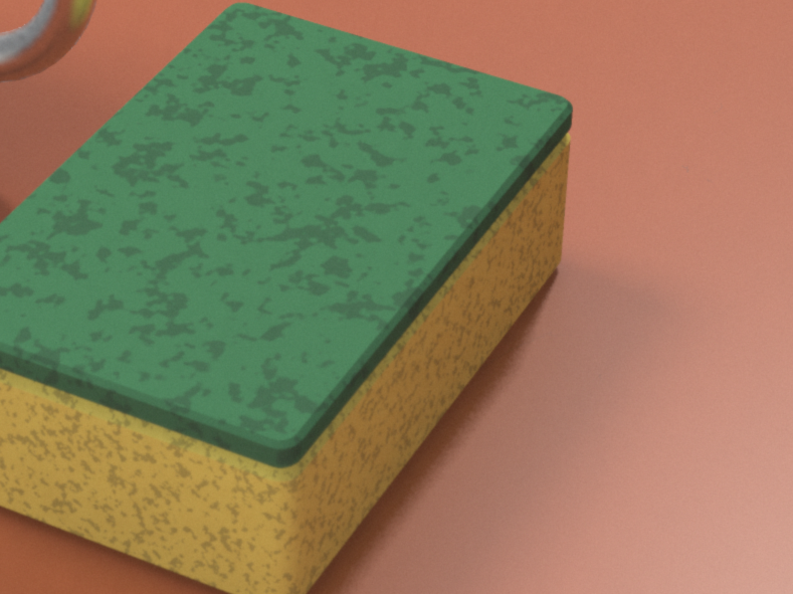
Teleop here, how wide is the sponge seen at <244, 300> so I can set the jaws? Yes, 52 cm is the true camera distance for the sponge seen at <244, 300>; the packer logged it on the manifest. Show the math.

Distance ≈ 52.0 cm (given)
Endpoints: (73, 154), (432, 429)
Apparent size = √((432 − 73)² + (429 − 154)²) = 452 px
Focal length ≈ 2860 px
True size = distance × apparent size / focal length = 52.0 × 452 / 2860 = 8.2 cm
